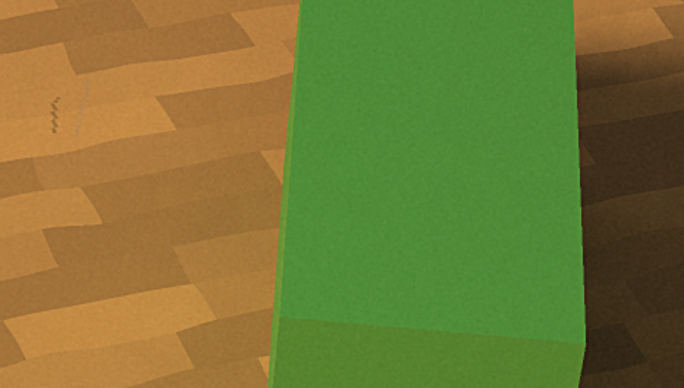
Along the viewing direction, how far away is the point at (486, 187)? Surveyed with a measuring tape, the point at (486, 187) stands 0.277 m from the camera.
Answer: 0.277 m
